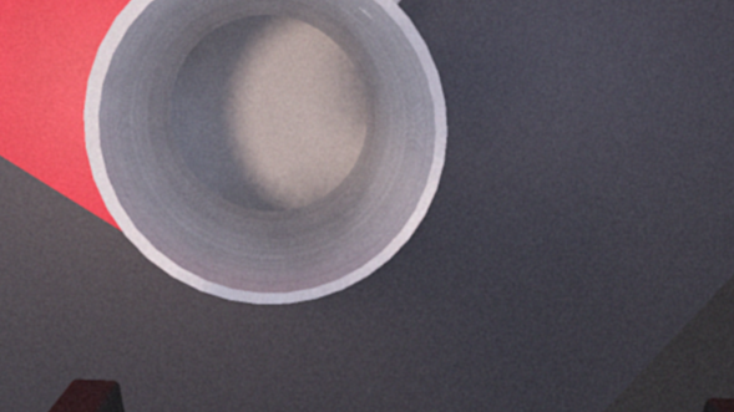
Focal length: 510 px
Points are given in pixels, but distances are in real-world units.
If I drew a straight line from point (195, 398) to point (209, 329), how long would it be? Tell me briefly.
Approximately 3.7 centimetres.
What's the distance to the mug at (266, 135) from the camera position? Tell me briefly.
Somewhere near 21.8 centimetres.
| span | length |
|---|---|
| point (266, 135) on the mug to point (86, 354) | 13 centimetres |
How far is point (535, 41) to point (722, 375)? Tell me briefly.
Straight line: 137.1 centimetres.
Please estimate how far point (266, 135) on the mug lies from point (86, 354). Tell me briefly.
I get 13 centimetres.
